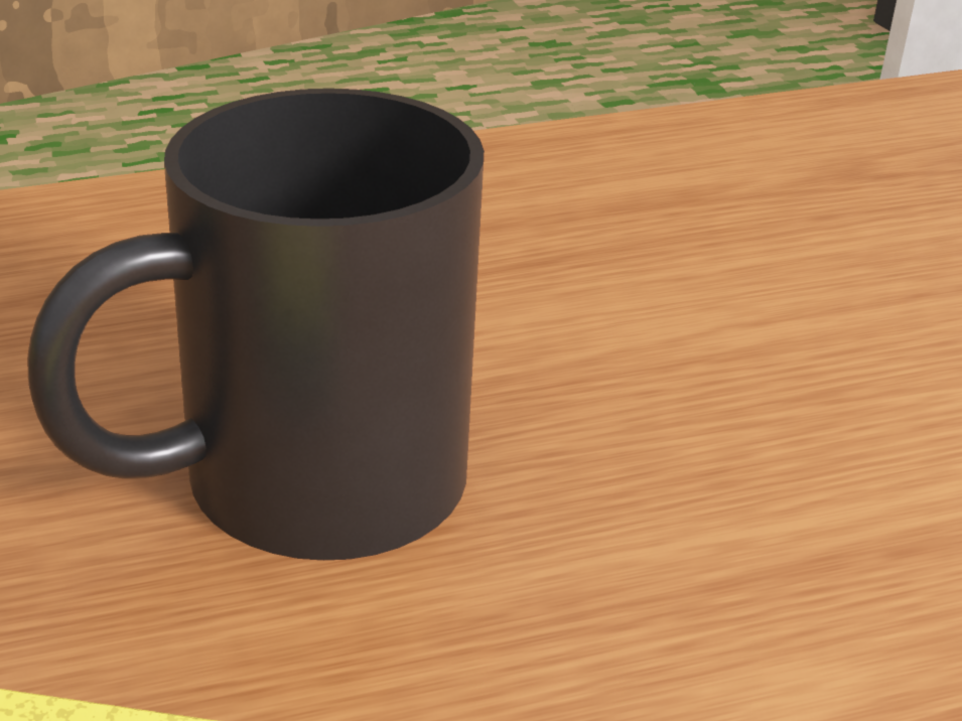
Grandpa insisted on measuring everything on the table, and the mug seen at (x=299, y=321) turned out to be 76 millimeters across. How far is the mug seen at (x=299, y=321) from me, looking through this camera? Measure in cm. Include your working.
Real span = 7.6 cm (as stated)
Endpoints: (41, 308), (473, 332)
Span in pixels = sqrt((473 - 41)^2 + (332 - 308)^2) = 433 px
Focal length: about 1410 px
Distance = focal length * real span / span in pixels = 1410 * 7.6 / 433 = 24.7 cm
